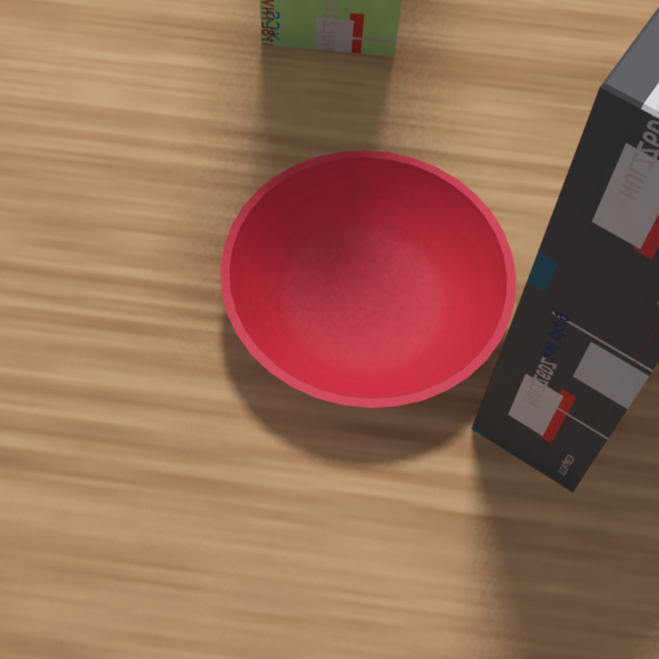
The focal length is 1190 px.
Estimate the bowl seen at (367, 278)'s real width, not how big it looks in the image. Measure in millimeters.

approximately 98 millimetres

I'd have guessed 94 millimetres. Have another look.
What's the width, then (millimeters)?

approximately 98 millimetres

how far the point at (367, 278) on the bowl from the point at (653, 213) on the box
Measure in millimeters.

approximately 168 millimetres

